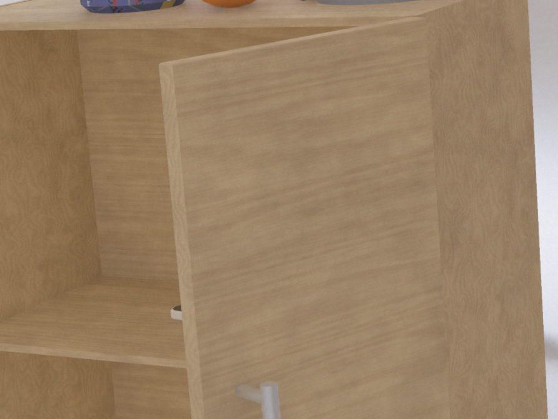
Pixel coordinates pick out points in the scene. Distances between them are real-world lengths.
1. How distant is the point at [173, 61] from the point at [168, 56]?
47 cm
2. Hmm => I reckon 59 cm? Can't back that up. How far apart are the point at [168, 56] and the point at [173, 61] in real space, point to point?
47 cm
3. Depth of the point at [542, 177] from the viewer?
317 cm
